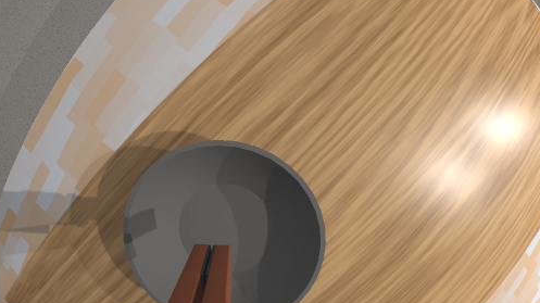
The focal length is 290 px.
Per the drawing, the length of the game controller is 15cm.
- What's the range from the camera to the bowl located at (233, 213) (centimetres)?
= 18.4
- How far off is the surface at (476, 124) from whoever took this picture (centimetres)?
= 19.3
